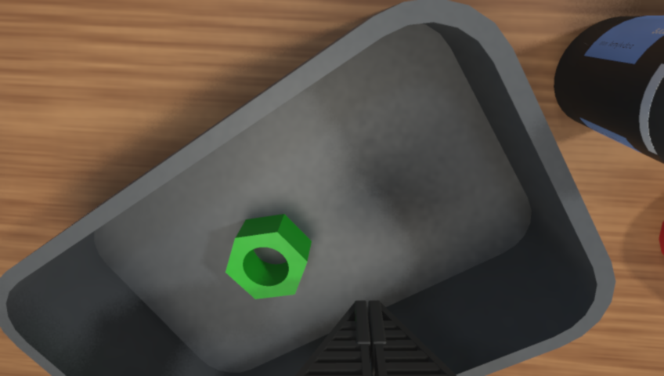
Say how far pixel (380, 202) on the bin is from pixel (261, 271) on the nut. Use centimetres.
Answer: 7.6 centimetres
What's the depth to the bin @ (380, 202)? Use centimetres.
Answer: 20.8 centimetres
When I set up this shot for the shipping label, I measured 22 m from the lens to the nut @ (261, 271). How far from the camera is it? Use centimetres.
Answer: That 22 m doesn't fit this picture. I'd estimate 21.9 centimetres.
